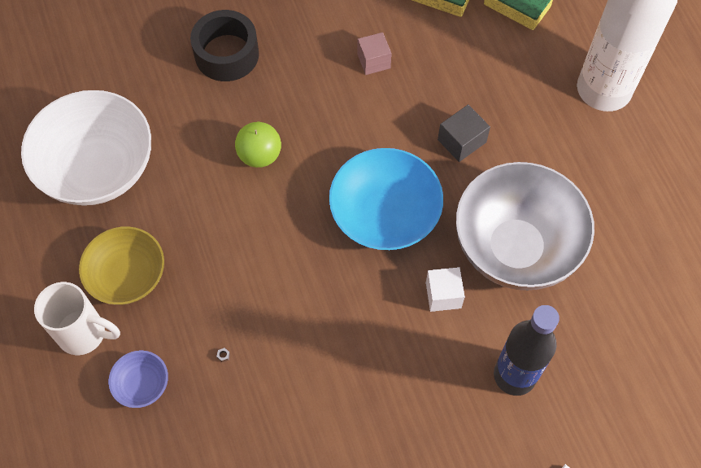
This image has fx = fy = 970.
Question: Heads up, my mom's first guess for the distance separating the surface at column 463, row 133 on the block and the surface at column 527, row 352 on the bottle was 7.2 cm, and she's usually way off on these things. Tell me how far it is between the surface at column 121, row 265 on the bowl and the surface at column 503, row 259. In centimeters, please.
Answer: 55

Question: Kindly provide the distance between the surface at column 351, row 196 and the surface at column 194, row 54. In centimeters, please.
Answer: 34

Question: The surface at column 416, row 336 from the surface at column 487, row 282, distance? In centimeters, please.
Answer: 13.2

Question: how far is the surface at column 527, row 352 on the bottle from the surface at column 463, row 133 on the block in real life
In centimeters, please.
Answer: 39.4

